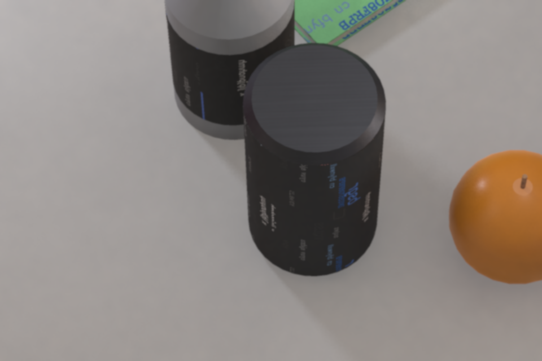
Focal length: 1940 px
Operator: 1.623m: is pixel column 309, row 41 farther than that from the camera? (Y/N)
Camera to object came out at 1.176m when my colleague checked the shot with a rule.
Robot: N
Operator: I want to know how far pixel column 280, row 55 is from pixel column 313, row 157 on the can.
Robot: 0.063m
